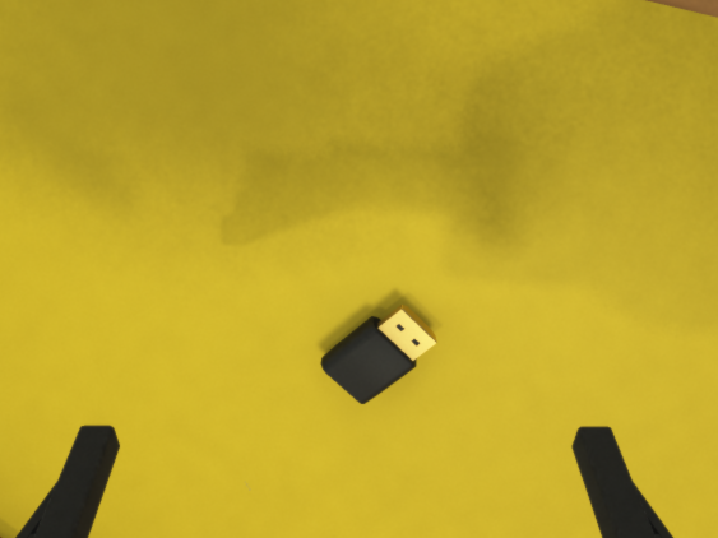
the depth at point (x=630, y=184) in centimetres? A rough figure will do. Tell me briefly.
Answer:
Maybe 16 centimetres.
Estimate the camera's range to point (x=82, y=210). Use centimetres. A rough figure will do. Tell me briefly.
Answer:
Around 17 centimetres.
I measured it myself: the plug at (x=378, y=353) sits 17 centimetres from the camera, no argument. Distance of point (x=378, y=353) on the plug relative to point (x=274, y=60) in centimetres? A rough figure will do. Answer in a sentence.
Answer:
It comes to 8 centimetres.
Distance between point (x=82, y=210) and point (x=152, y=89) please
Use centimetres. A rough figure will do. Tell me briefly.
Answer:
4 centimetres
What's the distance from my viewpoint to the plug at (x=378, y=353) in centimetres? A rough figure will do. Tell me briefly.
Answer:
Based on your figure, 17 centimetres.
